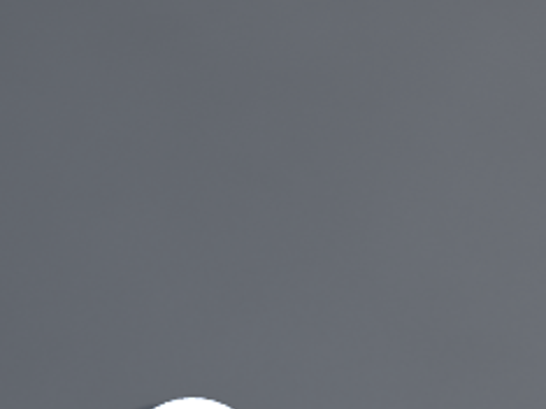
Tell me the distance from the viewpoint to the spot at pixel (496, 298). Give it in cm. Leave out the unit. 16
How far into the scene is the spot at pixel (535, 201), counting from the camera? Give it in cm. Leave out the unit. 17.1
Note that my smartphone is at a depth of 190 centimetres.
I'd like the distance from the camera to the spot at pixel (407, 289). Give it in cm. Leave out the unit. 16.1
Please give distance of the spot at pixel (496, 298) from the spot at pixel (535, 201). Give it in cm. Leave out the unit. 2
